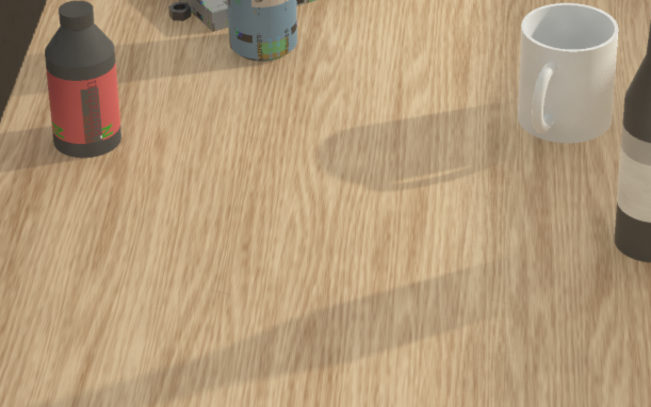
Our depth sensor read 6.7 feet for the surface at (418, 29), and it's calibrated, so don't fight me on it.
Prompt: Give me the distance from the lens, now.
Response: 6.7 feet.

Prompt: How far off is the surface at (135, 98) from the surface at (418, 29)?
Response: 1 foot.

